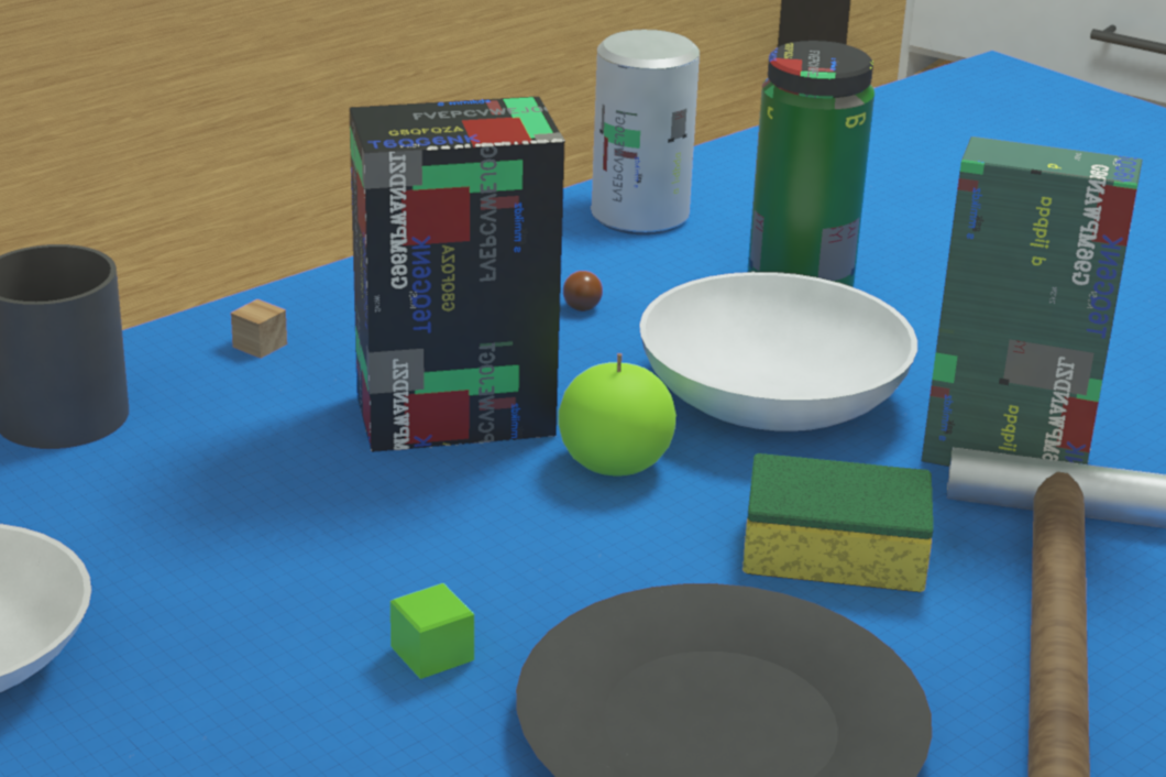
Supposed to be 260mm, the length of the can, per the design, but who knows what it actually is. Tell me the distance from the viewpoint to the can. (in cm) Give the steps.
Physical size ≈ 13.3 cm
Endpoints: (637, 234), (649, 30)
Size in the image = √((649 − 637)² + (234 − 30)²) = 204 px
Focal length ≈ 1980 px
Distance from the camera = focal length × physical size ÷ size in the image = 1980 × 13.3 ÷ 204 = 129.1 cm
